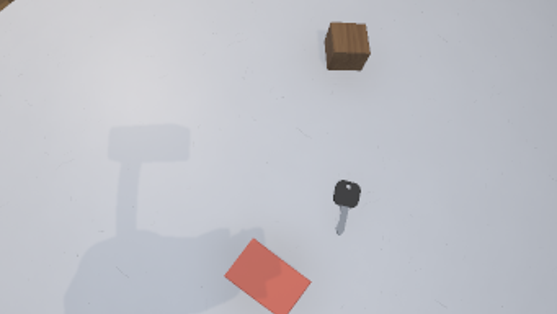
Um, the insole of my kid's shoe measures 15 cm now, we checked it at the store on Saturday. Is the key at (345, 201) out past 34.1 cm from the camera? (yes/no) No.
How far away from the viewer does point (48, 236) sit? Point (48, 236) sits about 27.1 cm away.
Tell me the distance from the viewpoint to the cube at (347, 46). 30 cm or so.
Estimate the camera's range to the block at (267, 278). Looks like 24.1 cm.
